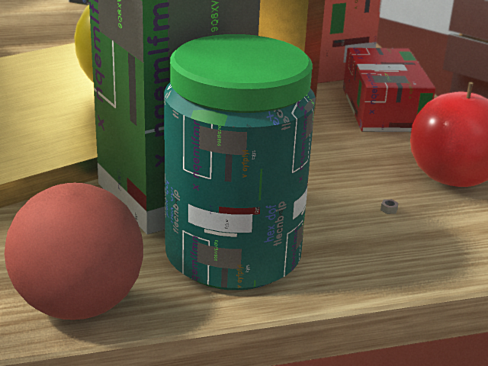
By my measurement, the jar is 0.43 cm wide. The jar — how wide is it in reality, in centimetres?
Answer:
It looks closer to 7.3 cm, so I'd double-check that 0.43 cm.
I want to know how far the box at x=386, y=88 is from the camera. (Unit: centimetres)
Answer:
59.7 cm.
